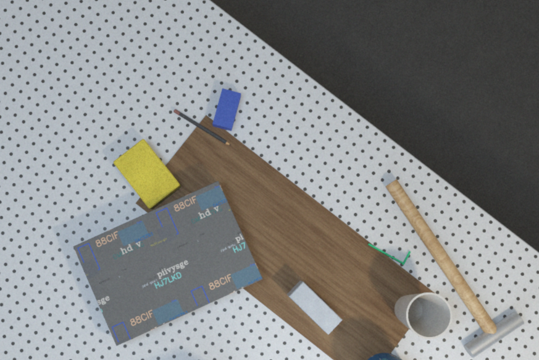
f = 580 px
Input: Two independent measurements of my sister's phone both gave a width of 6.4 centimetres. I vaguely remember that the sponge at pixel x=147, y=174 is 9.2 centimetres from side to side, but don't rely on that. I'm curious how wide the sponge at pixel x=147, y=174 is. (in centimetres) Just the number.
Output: 7
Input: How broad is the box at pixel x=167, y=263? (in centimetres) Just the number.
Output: 18.9
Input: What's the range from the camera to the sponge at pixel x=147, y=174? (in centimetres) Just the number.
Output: 105.6
